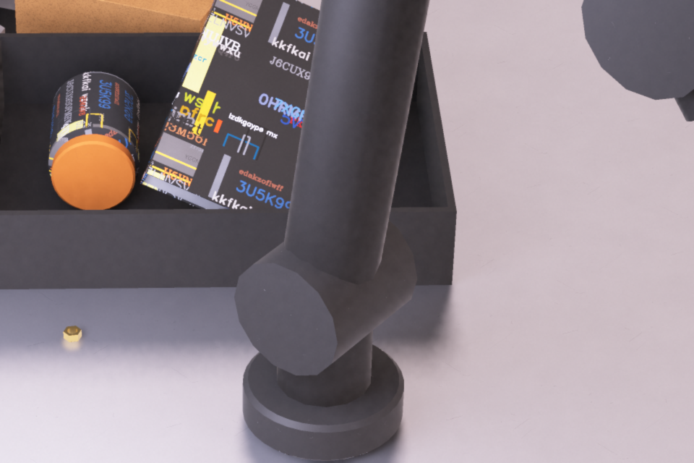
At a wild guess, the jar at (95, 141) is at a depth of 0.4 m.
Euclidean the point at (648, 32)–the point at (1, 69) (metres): 0.9
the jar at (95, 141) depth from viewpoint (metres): 2.1
